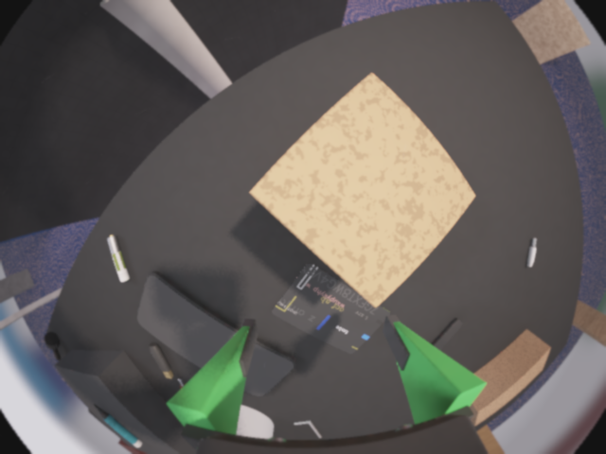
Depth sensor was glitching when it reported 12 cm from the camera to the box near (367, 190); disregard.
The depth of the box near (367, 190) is 9 cm.
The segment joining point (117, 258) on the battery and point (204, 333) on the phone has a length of 10.8 cm.
